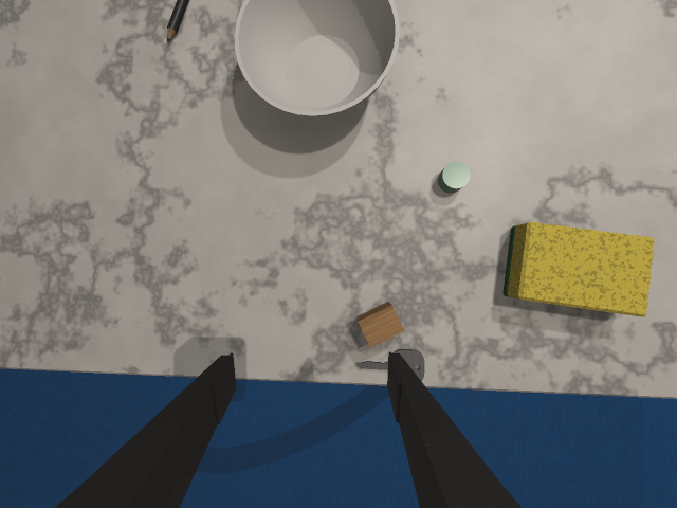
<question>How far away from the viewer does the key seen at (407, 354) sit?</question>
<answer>About 9.2 inches.</answer>
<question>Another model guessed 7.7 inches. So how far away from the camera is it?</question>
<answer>About 9.2 inches.</answer>
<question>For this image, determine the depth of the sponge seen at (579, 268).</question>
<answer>About 8.2 inches.</answer>
